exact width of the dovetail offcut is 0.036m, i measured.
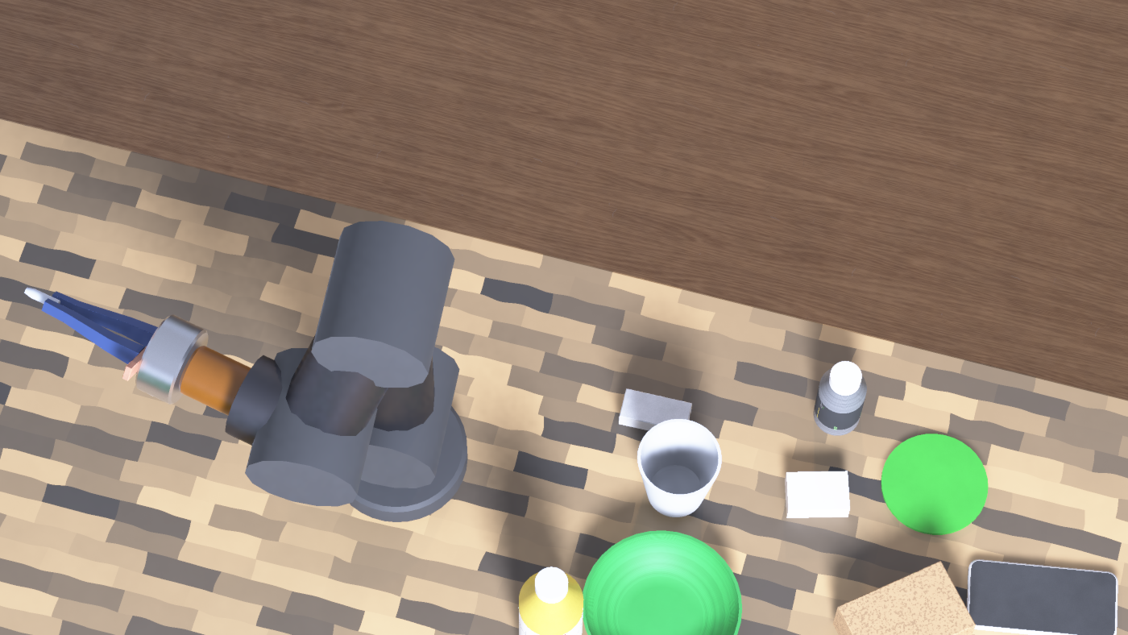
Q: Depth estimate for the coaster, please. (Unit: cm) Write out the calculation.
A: Actual size ≈ 10.3 cm
Edges: (897, 446), (972, 522)
Size in the image = √((972 − 897)² + (522 − 446)²) = 107 px
Focal length ≈ 3060 px
Depth = focal length × actual size / size in the image = 3060 × 10.3 / 107 = 294.6 cm
